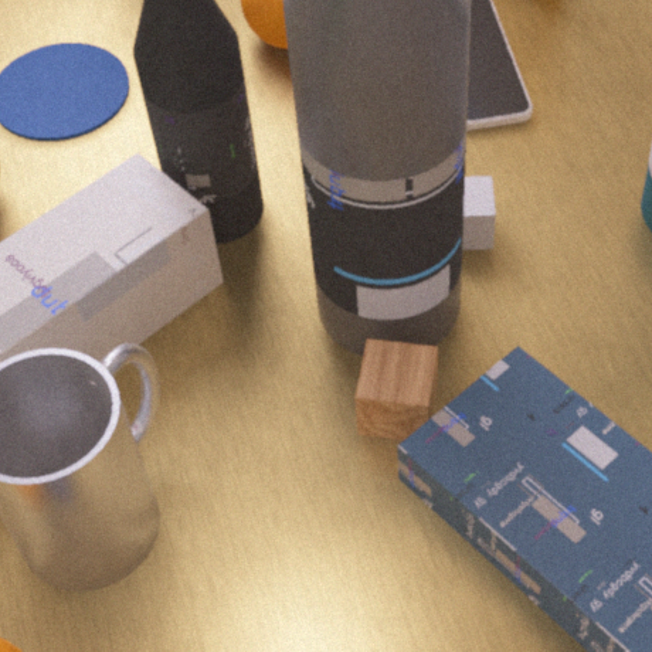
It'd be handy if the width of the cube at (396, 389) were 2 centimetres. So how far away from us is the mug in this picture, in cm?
67.1 centimetres
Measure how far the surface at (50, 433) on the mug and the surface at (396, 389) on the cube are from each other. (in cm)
18.5 centimetres
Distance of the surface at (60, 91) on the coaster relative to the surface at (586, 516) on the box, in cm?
48.7 centimetres
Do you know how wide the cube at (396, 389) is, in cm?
4.3 centimetres
